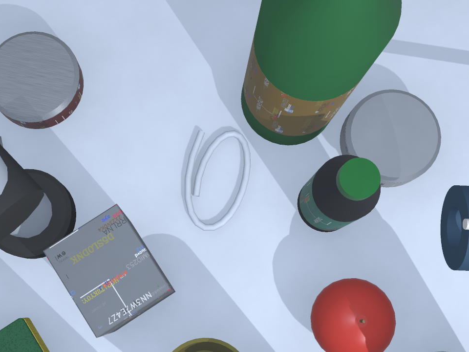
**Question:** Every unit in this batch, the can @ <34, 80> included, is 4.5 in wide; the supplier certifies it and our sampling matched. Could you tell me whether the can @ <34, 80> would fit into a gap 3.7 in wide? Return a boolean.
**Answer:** false

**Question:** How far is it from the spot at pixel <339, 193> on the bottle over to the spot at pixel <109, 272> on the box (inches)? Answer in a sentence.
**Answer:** The distance from the spot at pixel <339, 193> on the bottle to the spot at pixel <109, 272> on the box is 9.3 in.

